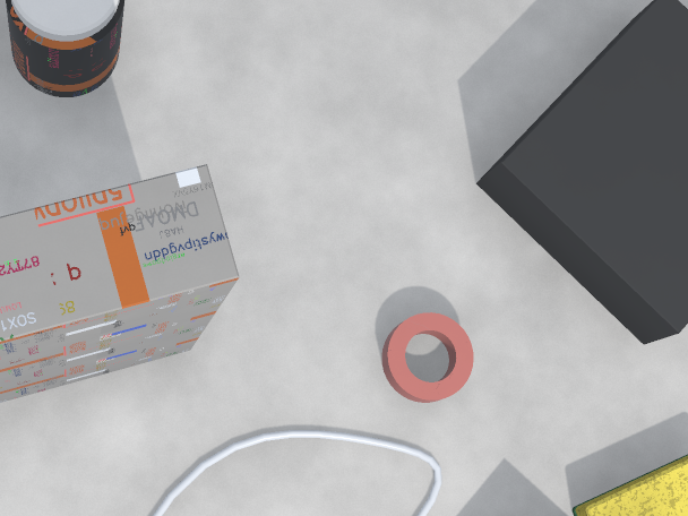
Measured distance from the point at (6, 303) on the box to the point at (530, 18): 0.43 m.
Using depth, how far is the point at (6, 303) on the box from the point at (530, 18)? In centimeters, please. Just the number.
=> 43
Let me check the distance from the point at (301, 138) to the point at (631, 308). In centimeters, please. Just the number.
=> 20.2
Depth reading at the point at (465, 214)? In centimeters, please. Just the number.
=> 88.3
